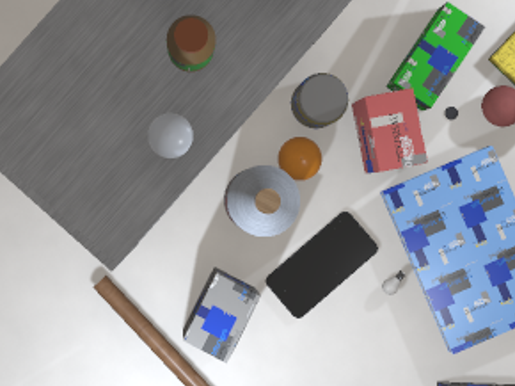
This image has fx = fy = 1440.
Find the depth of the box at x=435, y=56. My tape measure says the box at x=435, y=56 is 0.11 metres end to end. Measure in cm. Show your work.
True span = 11.0 cm (your figure)
Opposite edges: (414, 88), (464, 13)
Span in pixels = √((464 - 414)² + (88 - 13)²) = 90 px
Depth = focal length · true span / span in pixels = 1440 · 11.0 / 90 = 176.0 cm
